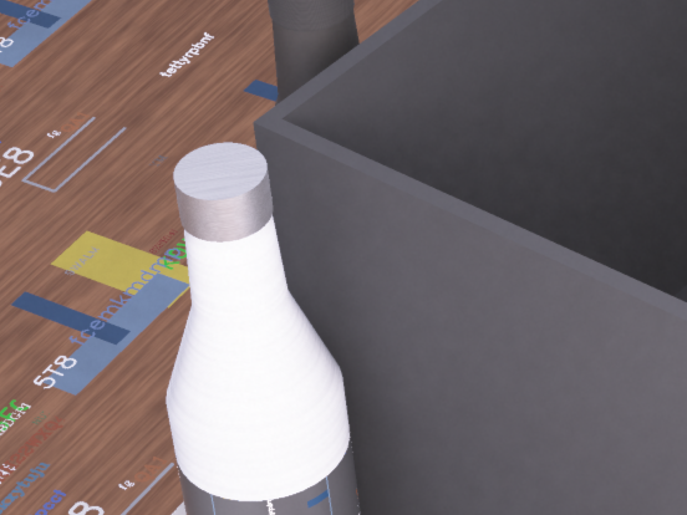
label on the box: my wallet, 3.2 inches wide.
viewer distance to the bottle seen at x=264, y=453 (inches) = 39.3
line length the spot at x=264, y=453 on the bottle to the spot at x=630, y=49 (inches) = 9.8
